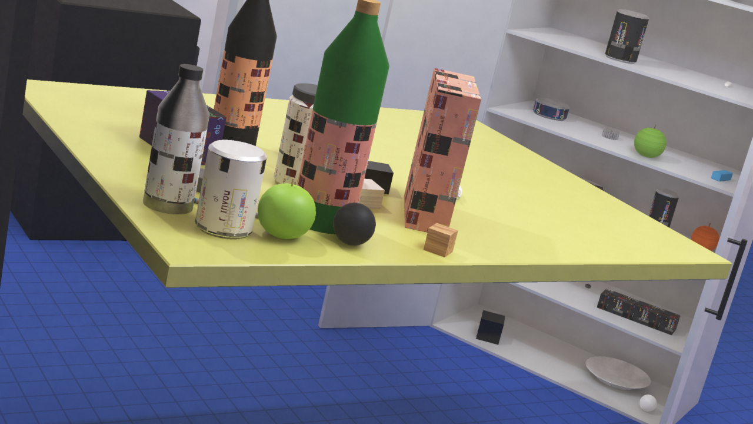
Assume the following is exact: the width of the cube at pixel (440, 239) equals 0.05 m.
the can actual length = 0.16 m
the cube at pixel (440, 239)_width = 0.05 m
